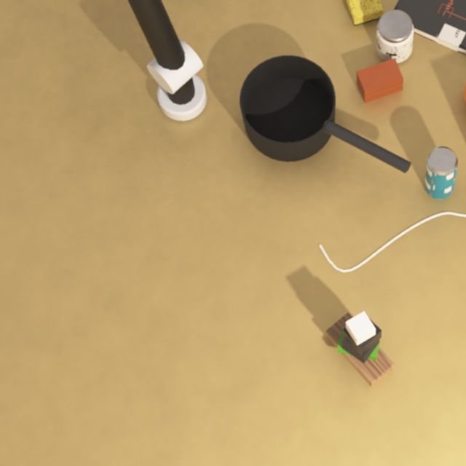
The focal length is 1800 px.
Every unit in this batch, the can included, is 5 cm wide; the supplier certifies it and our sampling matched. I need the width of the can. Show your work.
Actual span = 5.0 cm (given)
There's nothing to calculate: the width is 5.0 cm.
